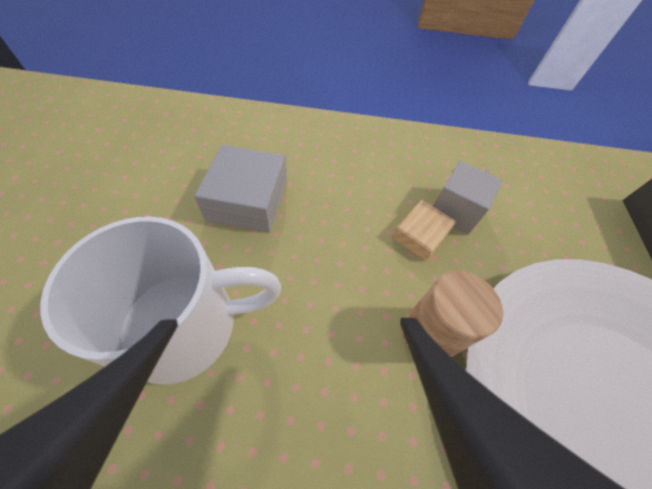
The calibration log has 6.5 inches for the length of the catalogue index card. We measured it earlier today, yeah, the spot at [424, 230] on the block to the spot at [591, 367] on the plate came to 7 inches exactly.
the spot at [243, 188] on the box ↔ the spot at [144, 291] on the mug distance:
5 inches
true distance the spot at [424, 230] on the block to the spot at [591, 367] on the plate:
7 inches
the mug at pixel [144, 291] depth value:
11 inches
